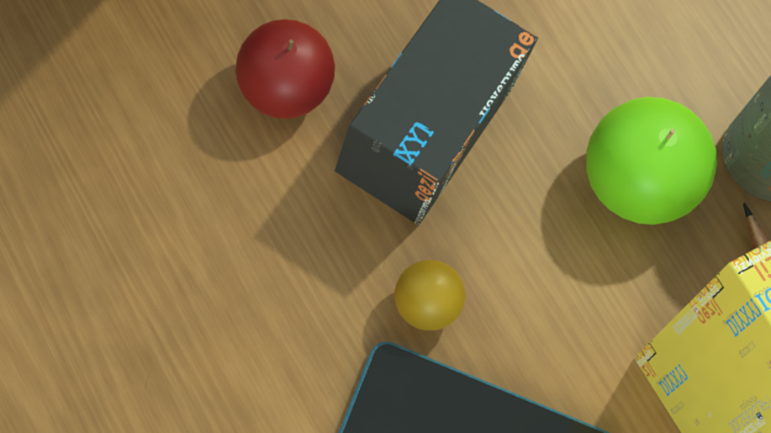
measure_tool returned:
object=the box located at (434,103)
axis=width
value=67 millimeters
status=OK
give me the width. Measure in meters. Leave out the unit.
0.067
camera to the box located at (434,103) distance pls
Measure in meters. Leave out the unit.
1.058
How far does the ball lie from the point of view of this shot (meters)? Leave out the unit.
1.047
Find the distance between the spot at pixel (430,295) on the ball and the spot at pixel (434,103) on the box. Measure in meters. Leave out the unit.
0.115
